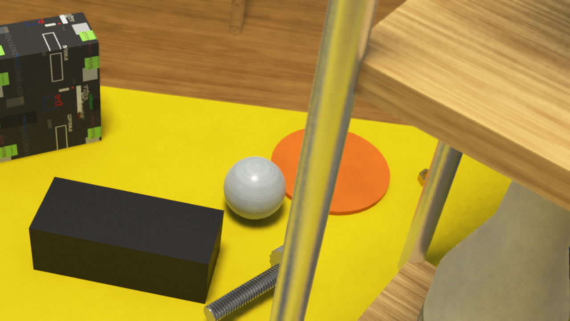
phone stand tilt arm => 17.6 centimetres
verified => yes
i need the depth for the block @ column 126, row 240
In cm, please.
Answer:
I'd say 52.8 centimetres.
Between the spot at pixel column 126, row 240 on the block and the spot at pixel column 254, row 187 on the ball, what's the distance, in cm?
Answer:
It's about 9.4 centimetres.
